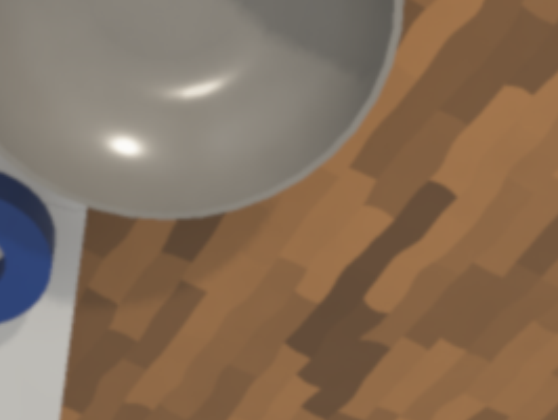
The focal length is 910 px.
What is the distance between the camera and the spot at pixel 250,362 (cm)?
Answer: 44.2 cm.
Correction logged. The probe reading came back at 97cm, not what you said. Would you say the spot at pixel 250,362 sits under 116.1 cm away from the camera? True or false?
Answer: True.
